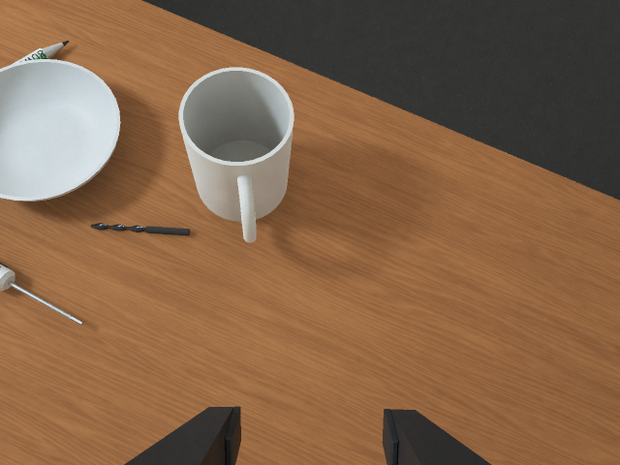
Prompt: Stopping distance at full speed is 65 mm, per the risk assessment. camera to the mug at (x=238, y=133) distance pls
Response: ~466 mm

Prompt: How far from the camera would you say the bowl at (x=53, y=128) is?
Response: ~467 mm

